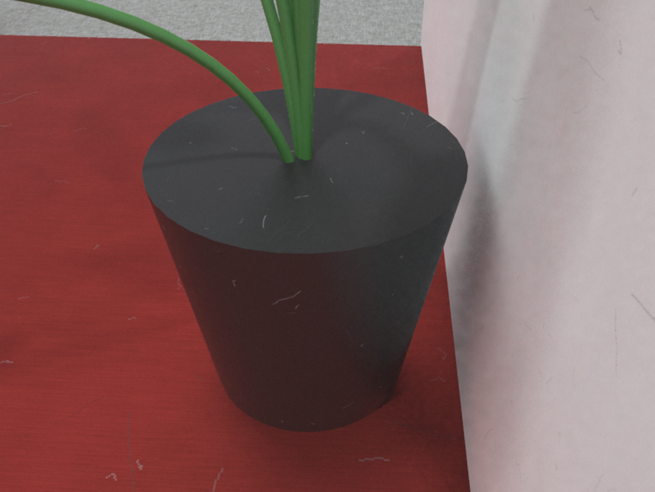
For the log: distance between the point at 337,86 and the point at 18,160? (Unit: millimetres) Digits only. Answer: 238
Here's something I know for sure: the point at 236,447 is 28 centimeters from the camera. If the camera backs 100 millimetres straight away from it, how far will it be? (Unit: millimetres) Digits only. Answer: 380
